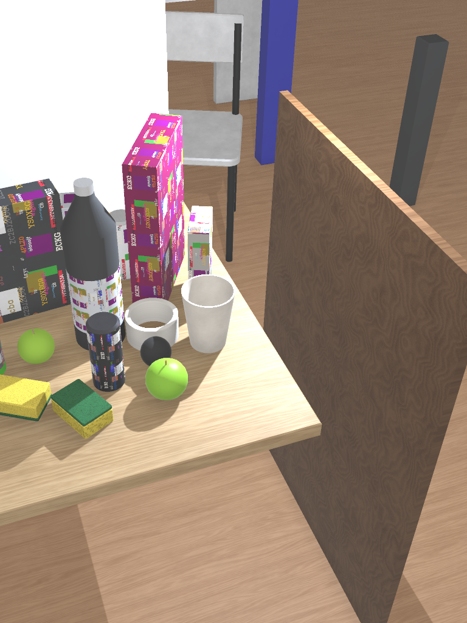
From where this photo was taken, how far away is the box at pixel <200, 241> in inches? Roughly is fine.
Its depth is about 51in.

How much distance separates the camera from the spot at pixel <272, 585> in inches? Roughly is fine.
I'd say 76in.

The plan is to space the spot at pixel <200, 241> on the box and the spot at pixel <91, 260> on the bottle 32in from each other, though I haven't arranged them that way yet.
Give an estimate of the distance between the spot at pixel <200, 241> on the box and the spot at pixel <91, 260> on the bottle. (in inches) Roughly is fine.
Estimated: 8in.

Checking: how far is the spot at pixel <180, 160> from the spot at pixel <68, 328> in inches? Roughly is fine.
15in or so.

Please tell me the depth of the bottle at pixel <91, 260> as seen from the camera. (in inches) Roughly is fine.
Its depth is about 46in.

